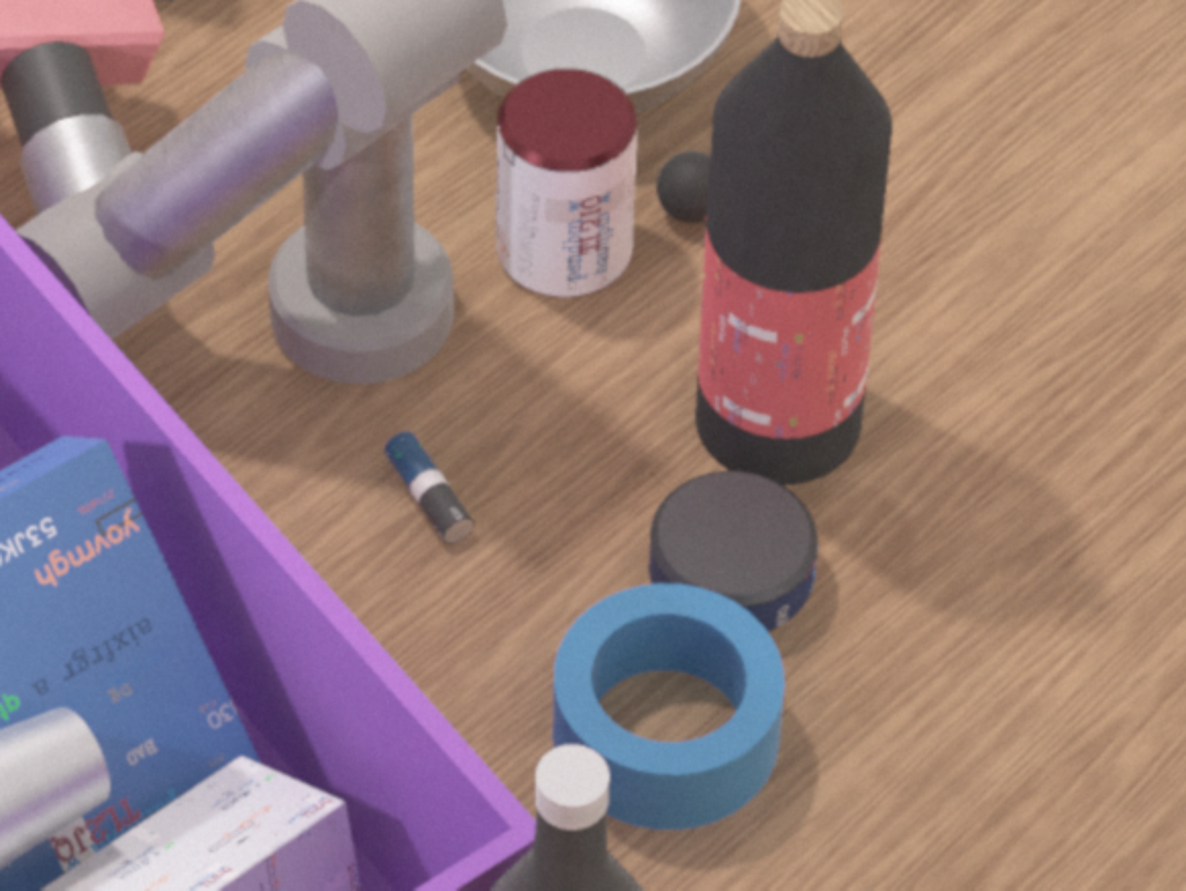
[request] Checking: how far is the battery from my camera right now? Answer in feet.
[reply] 7.4 feet.
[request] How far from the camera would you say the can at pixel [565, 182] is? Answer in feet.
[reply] 7.5 feet.
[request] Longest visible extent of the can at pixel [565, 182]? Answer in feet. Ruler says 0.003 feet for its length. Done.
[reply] That 0.003 feet doesn't fit this picture. I'd estimate 0.4 feet.
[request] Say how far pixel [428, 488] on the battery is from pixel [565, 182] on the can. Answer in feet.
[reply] 0.6 feet.
